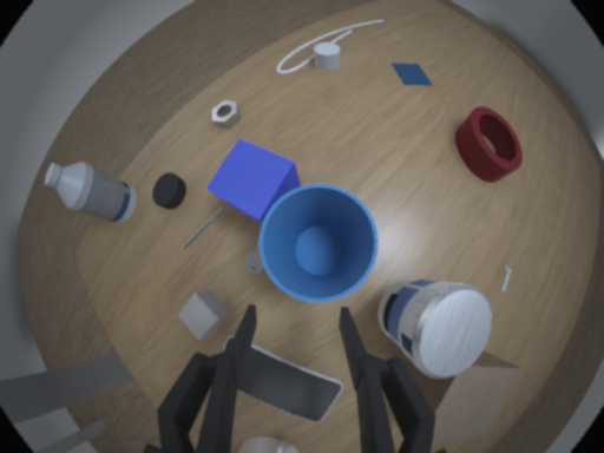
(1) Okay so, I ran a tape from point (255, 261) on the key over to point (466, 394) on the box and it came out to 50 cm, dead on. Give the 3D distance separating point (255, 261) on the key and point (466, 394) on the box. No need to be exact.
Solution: 50 cm
